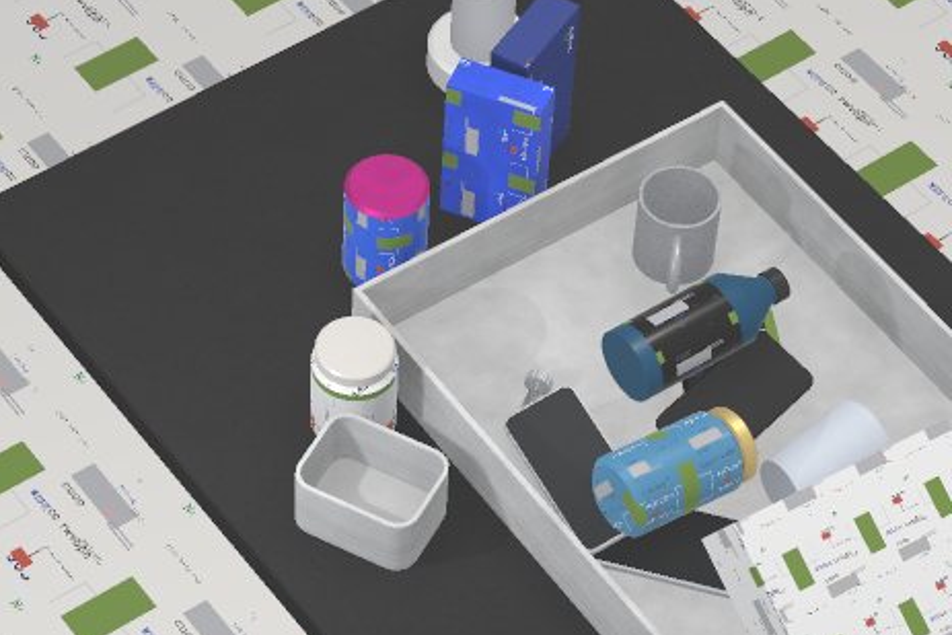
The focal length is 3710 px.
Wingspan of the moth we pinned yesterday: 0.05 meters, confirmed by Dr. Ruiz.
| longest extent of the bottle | 0.17 meters |
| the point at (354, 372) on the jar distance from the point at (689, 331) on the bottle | 0.28 meters |
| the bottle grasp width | 0.07 meters |
